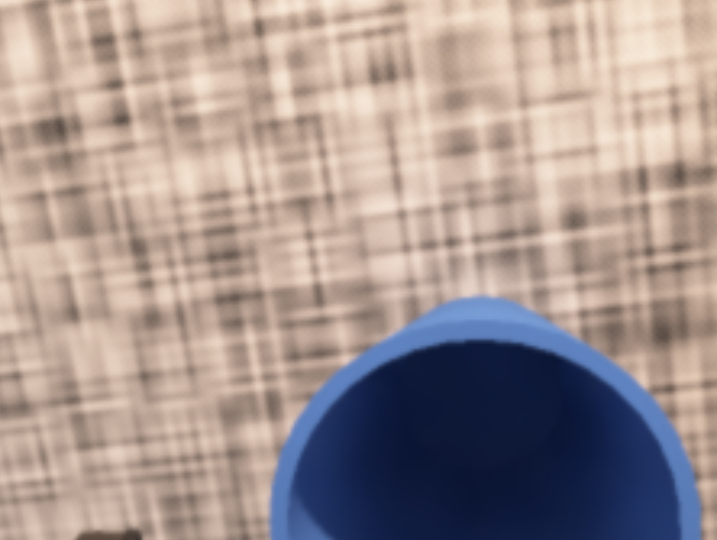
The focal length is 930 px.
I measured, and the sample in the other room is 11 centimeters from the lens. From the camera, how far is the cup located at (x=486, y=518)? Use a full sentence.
The cup located at (x=486, y=518) sits 20.9 centimeters from the camera.
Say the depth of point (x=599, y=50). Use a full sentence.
Measured from the camera, point (x=599, y=50) is 22.5 centimeters away.
